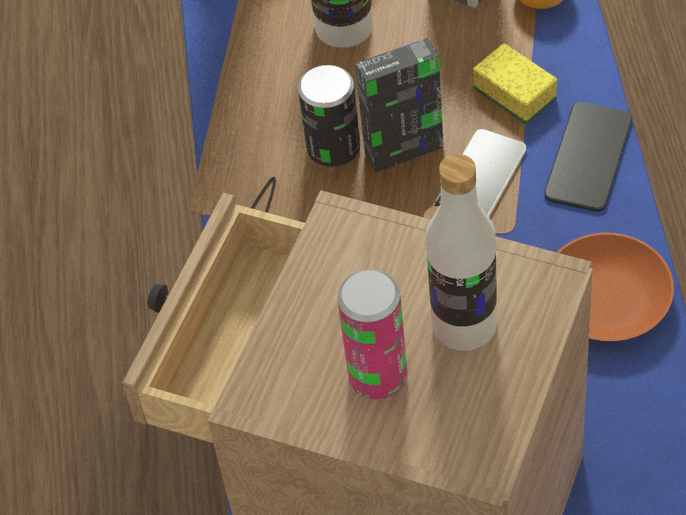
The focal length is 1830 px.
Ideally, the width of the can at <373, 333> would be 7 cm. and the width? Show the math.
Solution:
Distance ≈ 156.2 cm
Edge pixels: (343, 338), (402, 330)
Span in pixels = √((402 - 343)² + (338 - 330)²) = 60 px
Actual span = distance · span in pixels / focal length = 156.2 · 60 / 1830 = 5.1 cm
